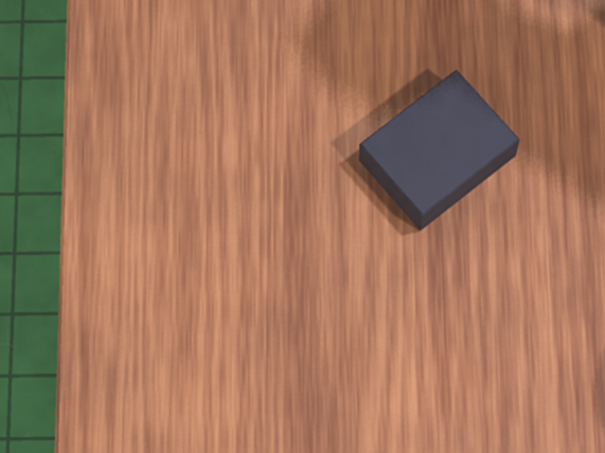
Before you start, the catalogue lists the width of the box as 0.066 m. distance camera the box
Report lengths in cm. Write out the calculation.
Real size ≈ 6.6 cm (given)
Edges: (386, 190), (490, 108)
Size in pixels = √((490 - 386)² + (190 - 108)²) = 132 px
Focal length ≈ 2150 px
Depth = focal length · real size / size in pixels = 2150 · 6.6 / 132 = 107.5 cm
